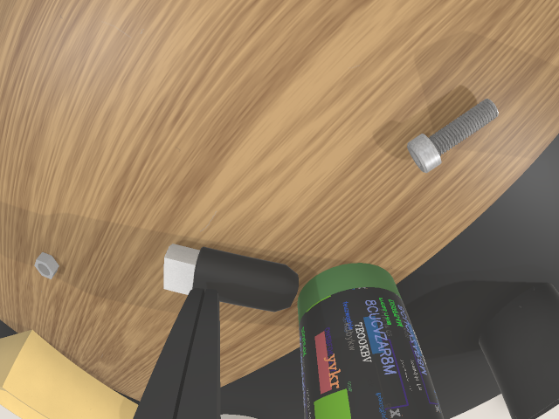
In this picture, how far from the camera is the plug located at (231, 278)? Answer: 107 mm
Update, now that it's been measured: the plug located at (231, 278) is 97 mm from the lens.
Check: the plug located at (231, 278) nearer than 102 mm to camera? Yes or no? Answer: yes
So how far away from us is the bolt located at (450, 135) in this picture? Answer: 75 mm
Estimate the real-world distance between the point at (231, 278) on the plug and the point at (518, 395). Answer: 177 mm
